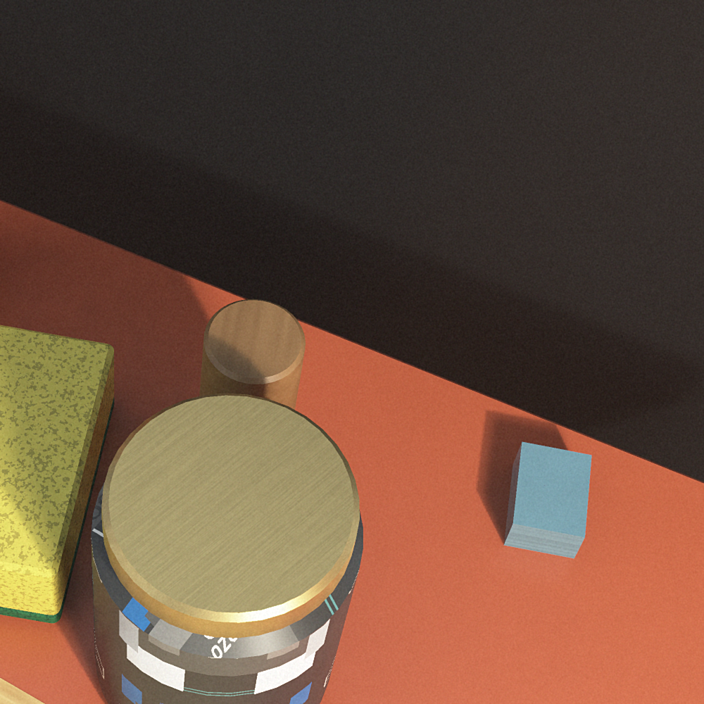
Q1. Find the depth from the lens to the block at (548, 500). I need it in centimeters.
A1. 62

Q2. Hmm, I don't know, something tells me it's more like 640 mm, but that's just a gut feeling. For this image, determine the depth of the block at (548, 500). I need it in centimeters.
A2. 62

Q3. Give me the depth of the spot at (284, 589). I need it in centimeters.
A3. 47.9

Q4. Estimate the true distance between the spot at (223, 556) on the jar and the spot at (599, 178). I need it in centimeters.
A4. 38.9

